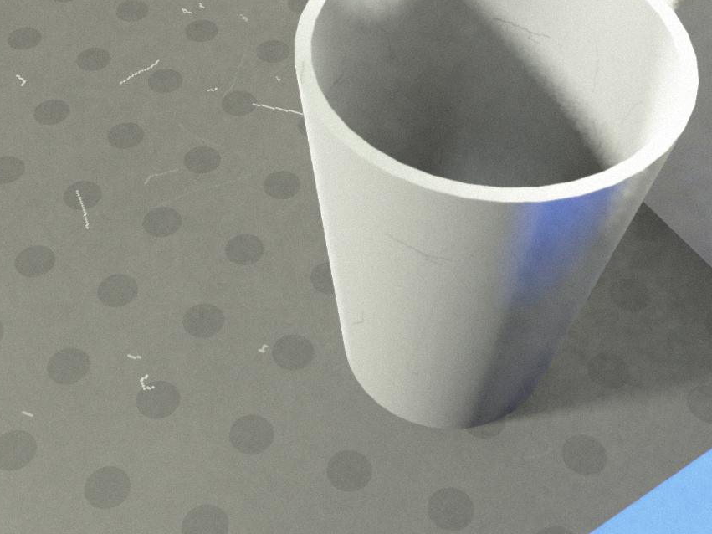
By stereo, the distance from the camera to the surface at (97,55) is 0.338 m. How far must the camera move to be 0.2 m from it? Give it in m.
0.138 m.
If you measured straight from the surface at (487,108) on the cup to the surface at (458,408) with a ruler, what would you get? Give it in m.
0.07 m.
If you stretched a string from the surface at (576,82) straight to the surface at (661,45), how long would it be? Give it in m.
0.029 m.
